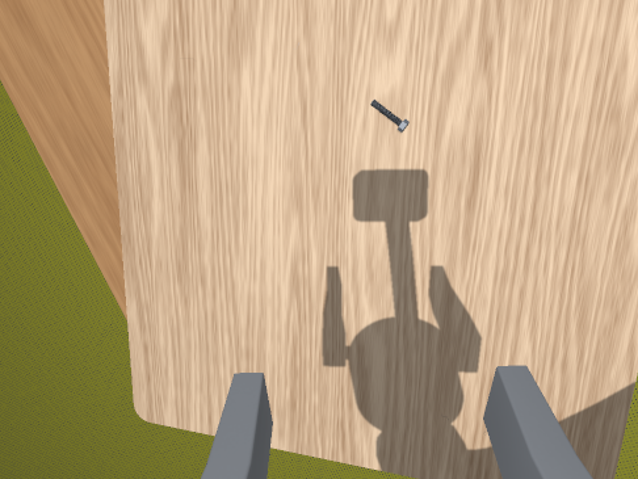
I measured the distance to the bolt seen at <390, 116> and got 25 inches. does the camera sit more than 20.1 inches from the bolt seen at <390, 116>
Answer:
yes
